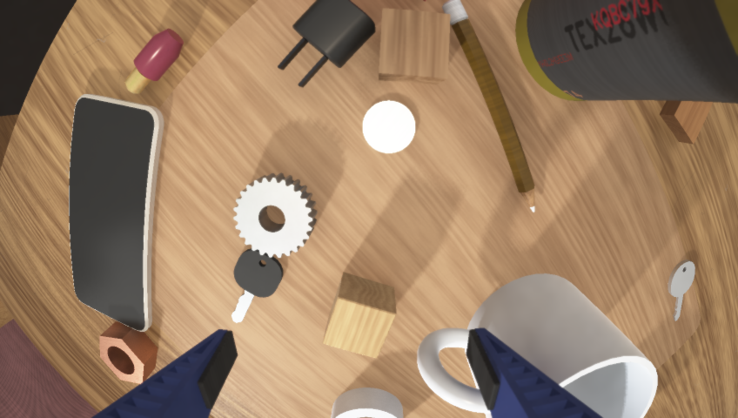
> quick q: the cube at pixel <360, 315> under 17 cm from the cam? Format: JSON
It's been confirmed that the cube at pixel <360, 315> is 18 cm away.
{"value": false}
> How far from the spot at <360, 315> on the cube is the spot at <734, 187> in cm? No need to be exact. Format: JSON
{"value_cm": 33}
